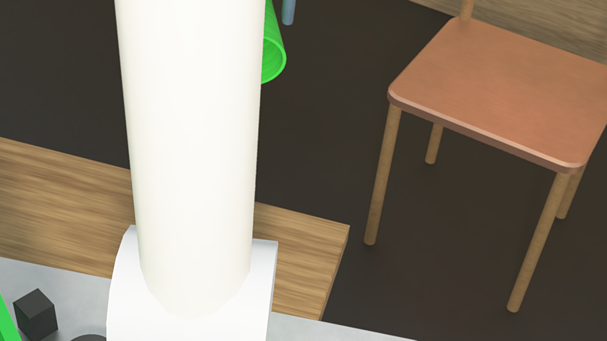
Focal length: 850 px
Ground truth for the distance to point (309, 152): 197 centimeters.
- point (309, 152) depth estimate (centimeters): 197
